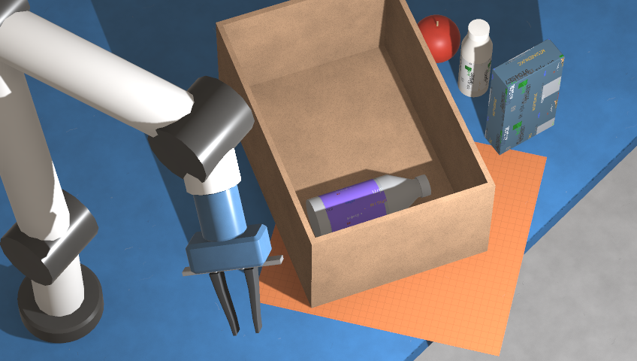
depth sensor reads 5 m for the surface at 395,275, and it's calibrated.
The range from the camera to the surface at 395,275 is 5 m.
